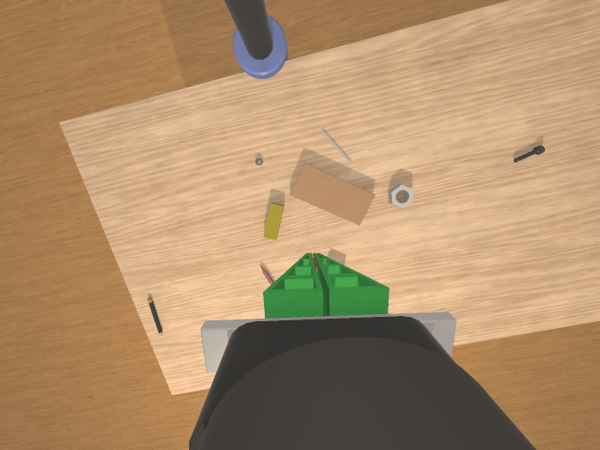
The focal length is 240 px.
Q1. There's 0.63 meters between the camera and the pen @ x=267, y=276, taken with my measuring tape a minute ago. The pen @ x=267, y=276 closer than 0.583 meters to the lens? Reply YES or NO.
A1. NO

